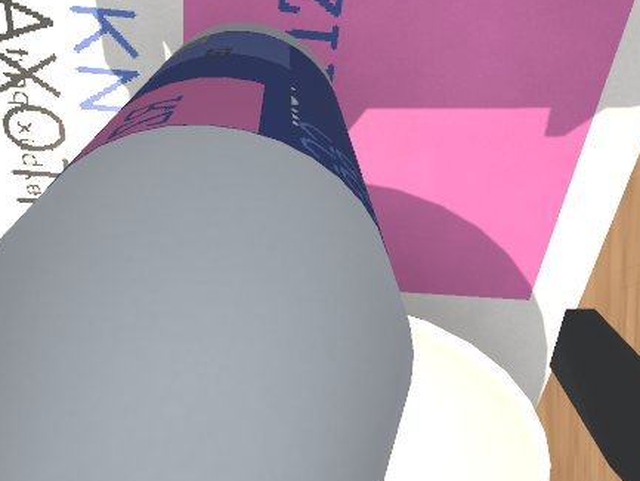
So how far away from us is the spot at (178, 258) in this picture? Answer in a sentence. It's about 4.3 cm away.
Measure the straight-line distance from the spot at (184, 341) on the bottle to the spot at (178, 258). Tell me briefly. About 0.7 cm, straight-line.
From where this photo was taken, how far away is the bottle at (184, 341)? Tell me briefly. 3.9 cm from the camera.
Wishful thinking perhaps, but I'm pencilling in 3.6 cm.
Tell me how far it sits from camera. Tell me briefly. Approximately 3.9 cm.
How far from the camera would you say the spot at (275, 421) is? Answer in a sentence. It's roughly 3.8 cm from the lens.
